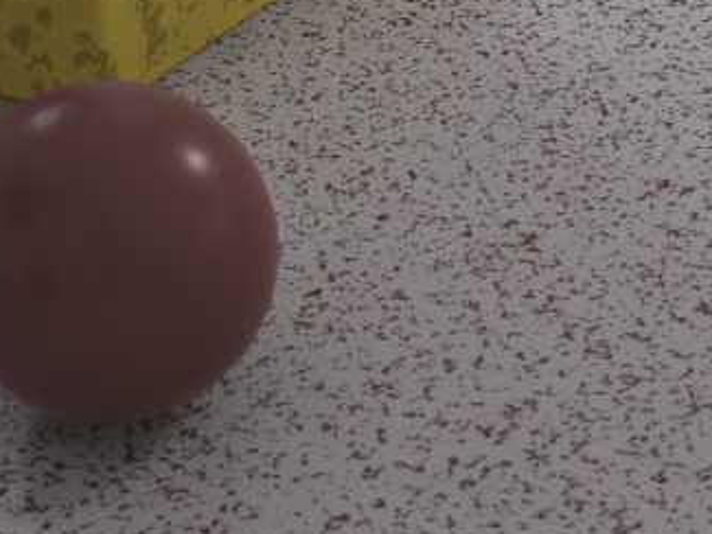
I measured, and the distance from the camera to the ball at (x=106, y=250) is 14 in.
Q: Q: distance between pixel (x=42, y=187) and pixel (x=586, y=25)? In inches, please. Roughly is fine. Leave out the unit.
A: 6
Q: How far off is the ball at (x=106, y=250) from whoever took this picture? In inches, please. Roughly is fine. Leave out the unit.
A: 14
